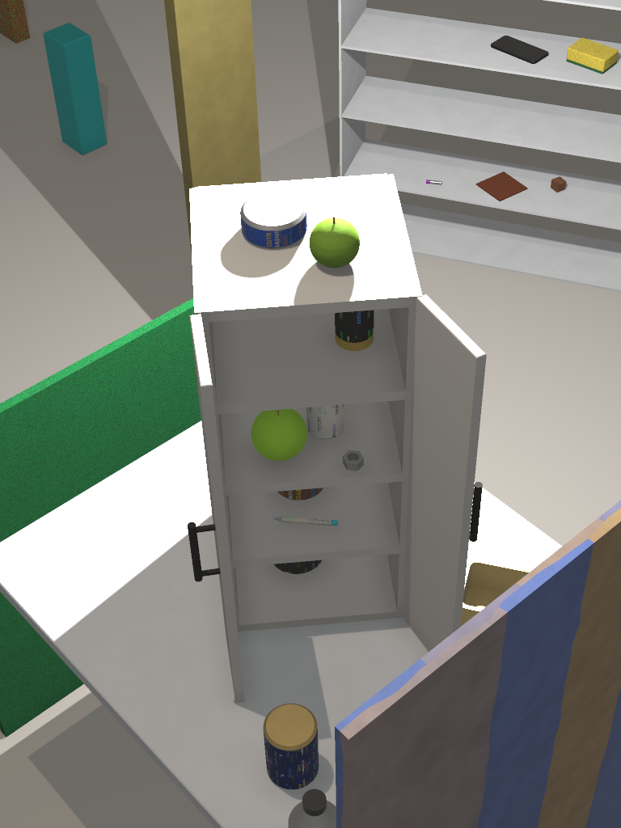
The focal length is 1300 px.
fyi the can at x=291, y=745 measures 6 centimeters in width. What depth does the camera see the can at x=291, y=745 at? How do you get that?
Actual span ≈ 6.0 cm (given)
Endpoints: (264, 747), (317, 745)
Span in the image = √((317 − 264)² + (747 − 745)²) = 53 px
Depth = focal length × actual span / span in the image = 1300 × 6.0 / 53 = 147.2 cm
